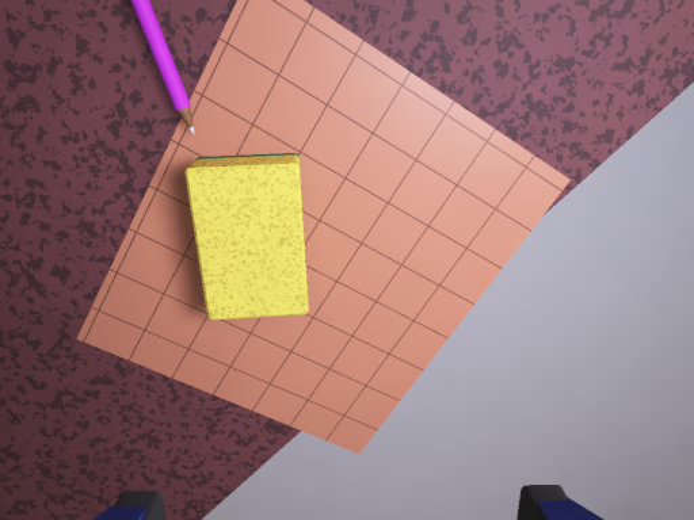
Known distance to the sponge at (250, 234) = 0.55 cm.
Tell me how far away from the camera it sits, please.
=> Roughly 34.6 cm. The 0.55 cm figure must have the wrong number or unit.
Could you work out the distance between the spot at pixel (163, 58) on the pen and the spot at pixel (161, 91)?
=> The distance is about 2.5 cm.
